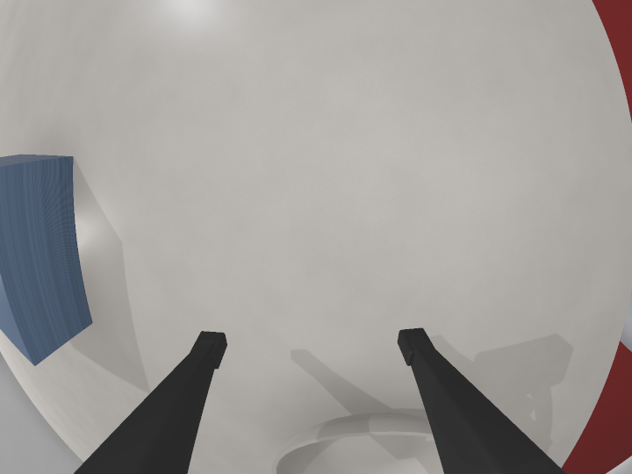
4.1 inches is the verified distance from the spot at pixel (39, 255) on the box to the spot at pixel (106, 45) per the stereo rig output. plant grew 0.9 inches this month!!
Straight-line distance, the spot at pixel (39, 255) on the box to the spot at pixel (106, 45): 4.1 inches.
